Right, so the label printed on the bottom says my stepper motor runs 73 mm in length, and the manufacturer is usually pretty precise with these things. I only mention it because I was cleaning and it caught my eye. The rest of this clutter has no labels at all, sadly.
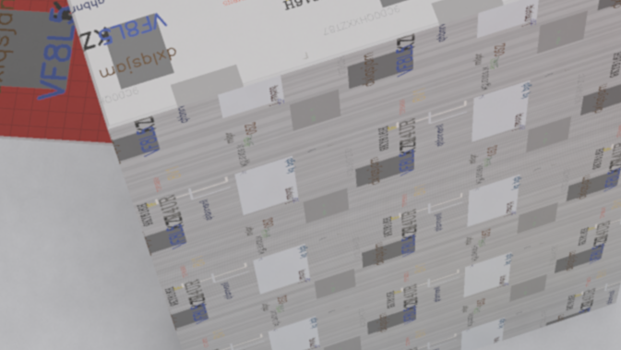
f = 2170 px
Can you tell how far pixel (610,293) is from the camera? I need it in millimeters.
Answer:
895 mm.
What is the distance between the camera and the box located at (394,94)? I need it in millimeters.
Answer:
642 mm.
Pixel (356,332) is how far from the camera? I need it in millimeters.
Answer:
834 mm.
